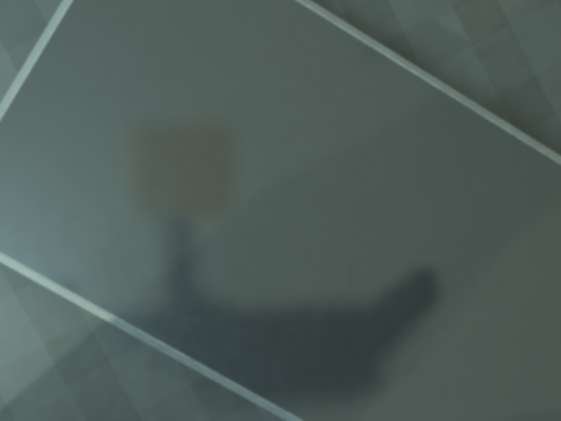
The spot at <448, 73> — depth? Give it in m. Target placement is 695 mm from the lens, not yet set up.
0.152
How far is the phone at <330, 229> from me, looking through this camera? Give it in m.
0.142
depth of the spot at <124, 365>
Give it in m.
0.147
